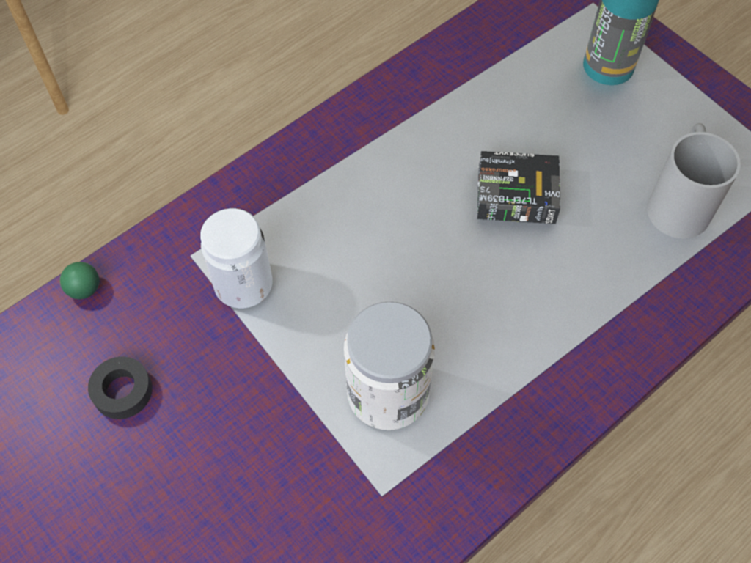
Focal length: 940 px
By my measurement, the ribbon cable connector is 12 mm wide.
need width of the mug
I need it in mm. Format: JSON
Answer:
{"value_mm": 68}
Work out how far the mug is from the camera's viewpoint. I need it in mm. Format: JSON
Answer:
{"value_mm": 969}
